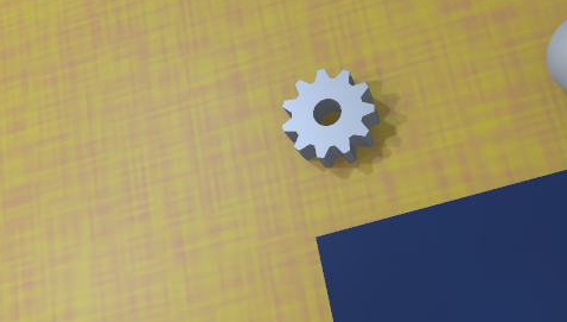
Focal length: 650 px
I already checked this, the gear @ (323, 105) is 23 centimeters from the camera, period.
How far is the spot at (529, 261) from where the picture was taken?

19.7 centimeters

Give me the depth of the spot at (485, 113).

21.9 centimeters

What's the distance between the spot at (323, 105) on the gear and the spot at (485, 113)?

5.6 centimeters

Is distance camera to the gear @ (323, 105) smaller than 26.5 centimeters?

yep

